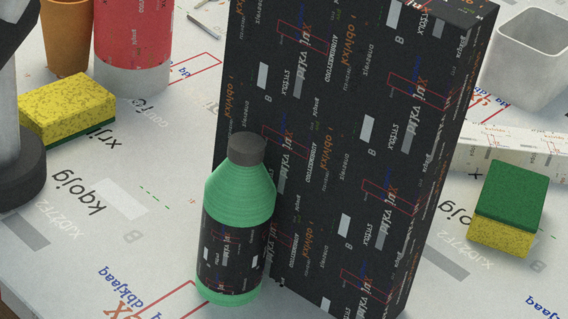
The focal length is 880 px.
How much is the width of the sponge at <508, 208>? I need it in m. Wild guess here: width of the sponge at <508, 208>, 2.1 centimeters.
0.062
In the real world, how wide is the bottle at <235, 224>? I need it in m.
0.058
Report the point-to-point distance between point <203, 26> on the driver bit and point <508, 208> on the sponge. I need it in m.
0.48
